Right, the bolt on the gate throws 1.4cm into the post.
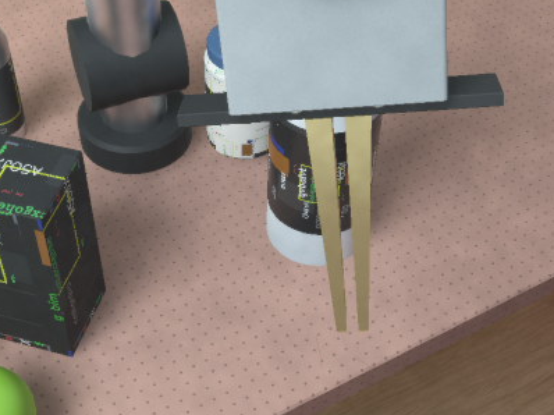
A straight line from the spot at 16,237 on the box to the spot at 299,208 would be 23cm long.
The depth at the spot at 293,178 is 76cm.
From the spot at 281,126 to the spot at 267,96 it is 34cm.
